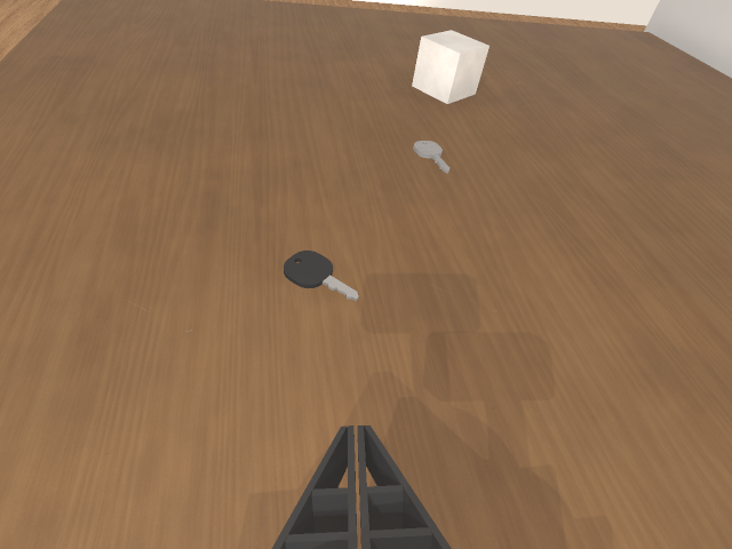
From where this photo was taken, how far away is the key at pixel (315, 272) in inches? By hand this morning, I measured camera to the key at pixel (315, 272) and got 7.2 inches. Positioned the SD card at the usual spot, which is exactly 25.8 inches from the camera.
It's 7.2 inches away.

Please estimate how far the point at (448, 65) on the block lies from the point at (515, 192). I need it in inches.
It comes to 4.7 inches.

